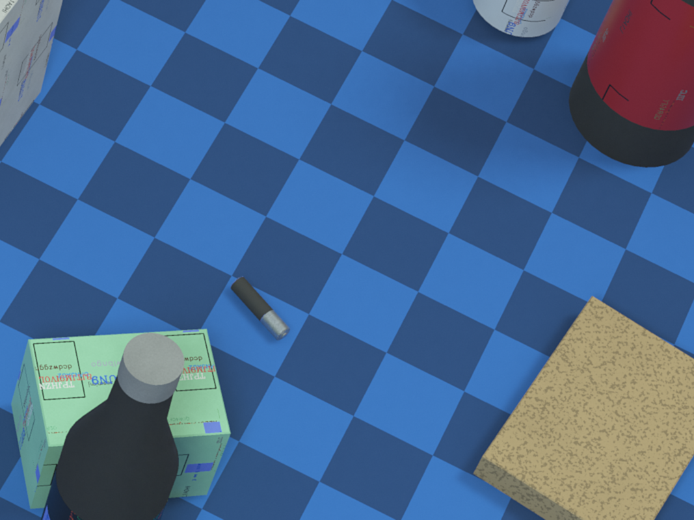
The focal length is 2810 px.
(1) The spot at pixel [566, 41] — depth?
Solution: 6.1 feet
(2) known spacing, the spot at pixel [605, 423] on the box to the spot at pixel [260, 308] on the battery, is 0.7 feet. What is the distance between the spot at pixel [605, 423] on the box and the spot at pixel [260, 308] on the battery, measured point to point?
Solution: 0.7 feet
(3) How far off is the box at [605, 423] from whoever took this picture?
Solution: 5.4 feet
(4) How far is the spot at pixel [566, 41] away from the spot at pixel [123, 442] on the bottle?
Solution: 1.9 feet
